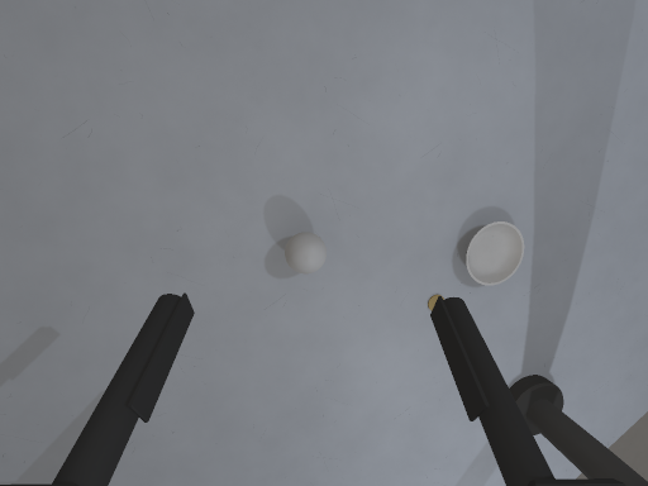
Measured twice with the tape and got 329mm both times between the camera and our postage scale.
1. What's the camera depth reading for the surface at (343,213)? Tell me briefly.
Measured from the camera, the surface at (343,213) is 302mm away.
